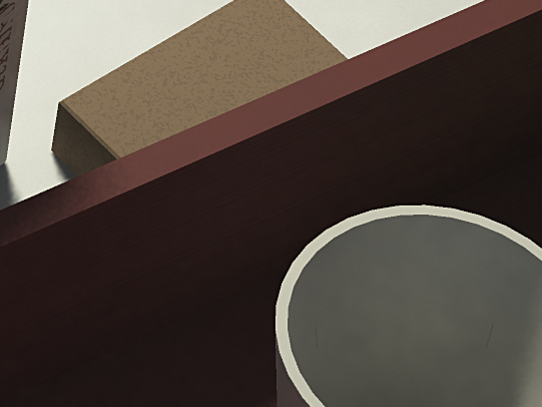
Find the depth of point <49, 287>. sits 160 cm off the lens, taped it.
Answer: 160 cm
